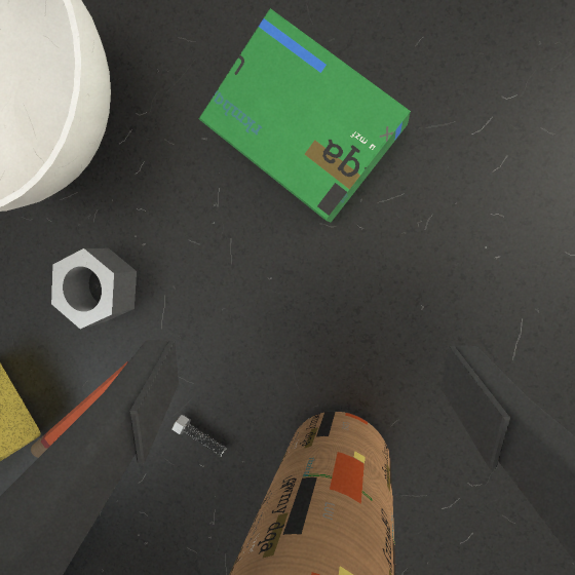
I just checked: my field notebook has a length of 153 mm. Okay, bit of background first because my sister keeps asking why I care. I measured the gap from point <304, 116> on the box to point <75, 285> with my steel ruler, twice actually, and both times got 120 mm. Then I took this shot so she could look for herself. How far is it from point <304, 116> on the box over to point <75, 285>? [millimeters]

120 mm

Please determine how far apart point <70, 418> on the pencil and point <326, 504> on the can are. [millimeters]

137 mm

